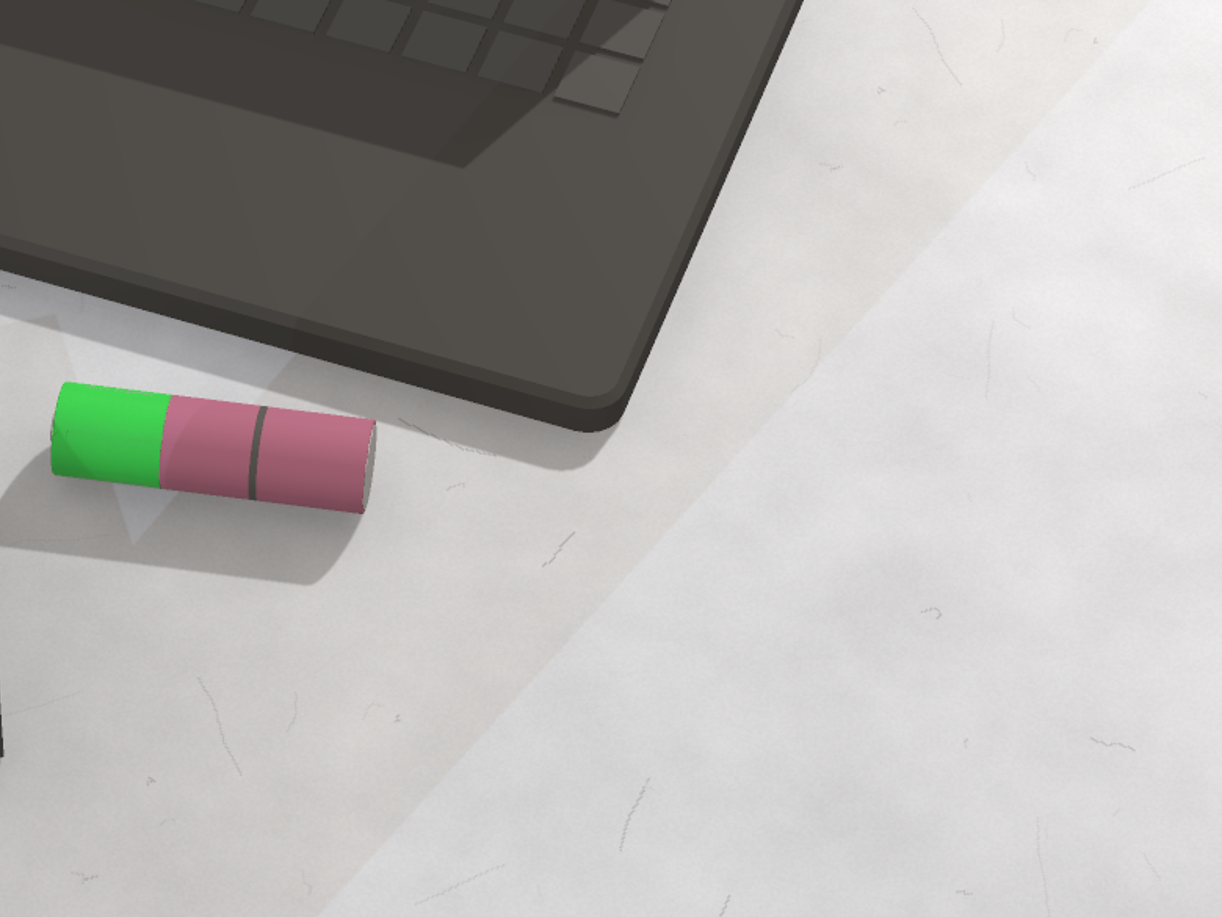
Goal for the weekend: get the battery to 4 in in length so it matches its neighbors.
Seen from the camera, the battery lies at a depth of 43 in.
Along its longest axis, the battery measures 3 in.
